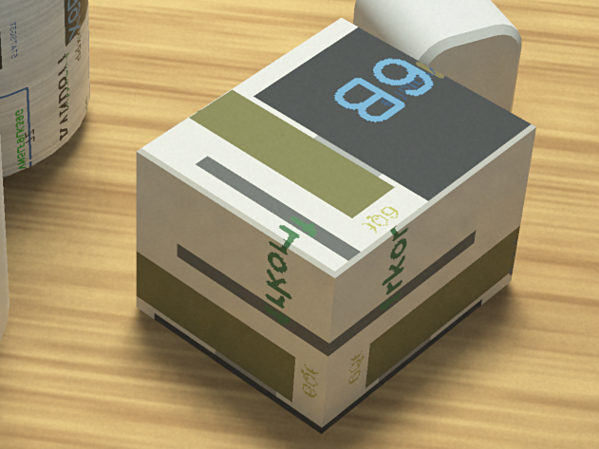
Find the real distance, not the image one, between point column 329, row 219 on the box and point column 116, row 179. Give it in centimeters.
9 cm
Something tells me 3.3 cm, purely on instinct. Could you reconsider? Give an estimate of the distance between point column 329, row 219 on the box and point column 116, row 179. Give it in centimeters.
9 cm
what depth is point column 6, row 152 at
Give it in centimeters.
48.8 cm
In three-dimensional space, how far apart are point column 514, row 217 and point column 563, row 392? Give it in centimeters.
3.9 cm
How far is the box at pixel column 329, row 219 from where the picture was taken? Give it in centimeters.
42.7 cm
